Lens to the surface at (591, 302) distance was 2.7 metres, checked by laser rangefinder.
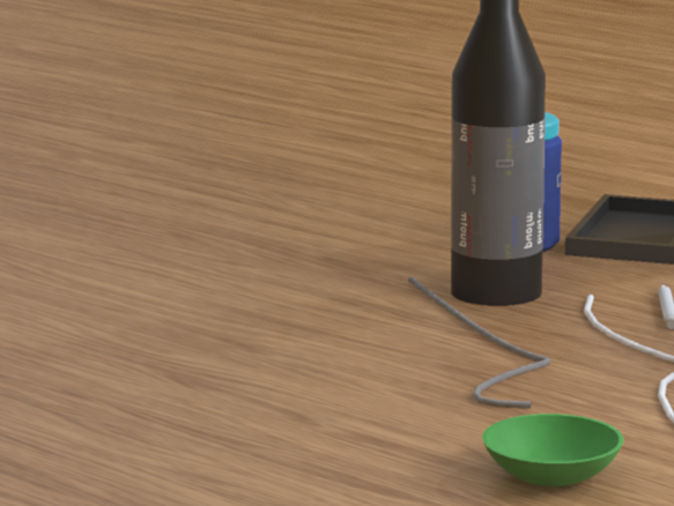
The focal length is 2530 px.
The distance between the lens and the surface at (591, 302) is 2.7 metres.
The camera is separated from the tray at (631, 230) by 3 metres.
